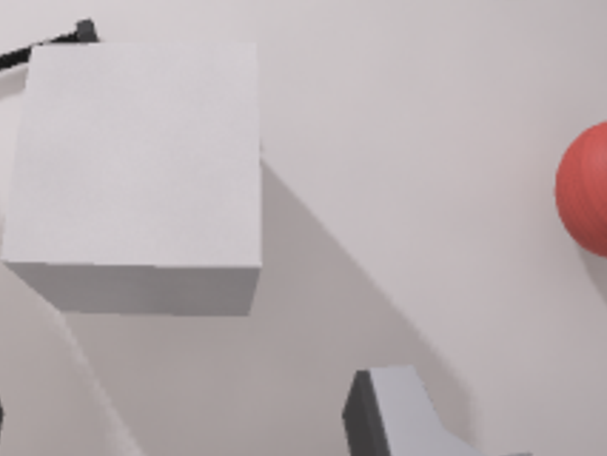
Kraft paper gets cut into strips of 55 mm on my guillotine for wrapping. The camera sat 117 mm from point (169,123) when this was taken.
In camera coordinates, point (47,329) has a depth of 147 mm.
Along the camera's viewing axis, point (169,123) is 117 mm out.
